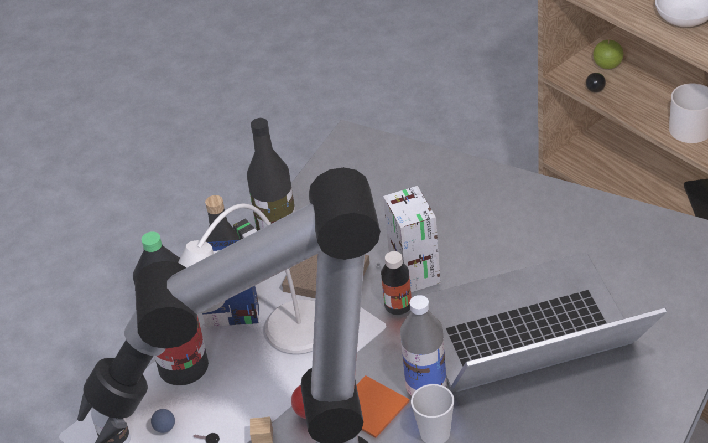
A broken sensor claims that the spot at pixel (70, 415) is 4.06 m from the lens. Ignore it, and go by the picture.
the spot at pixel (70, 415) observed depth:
3.65 m.
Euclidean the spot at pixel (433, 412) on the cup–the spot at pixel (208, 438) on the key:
0.37 m.
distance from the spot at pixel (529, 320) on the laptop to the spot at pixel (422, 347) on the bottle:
0.28 m.
